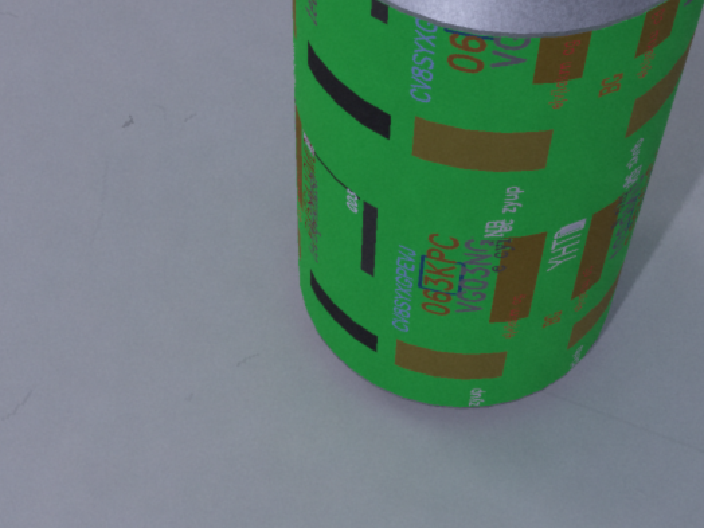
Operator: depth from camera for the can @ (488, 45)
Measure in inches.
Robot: Approx. 8.2 in.
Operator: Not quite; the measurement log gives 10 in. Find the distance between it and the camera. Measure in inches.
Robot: 10 in.
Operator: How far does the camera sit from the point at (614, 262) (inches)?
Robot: Approx. 13.5 in.
